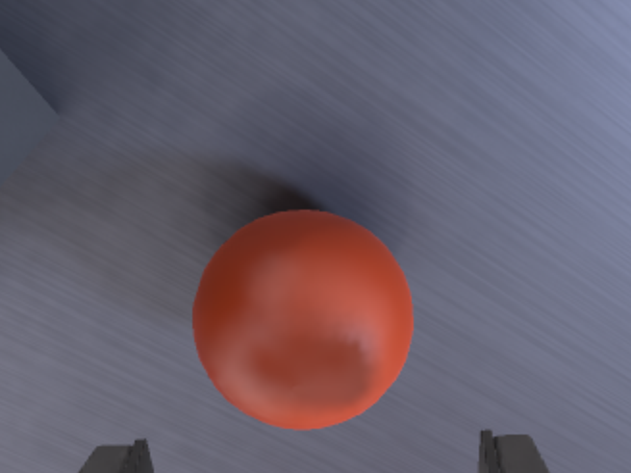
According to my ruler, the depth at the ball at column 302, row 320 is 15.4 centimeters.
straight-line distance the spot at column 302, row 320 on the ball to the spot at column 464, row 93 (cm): 6.6
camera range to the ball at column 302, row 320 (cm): 15.4
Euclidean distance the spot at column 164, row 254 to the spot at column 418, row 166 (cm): 6.8
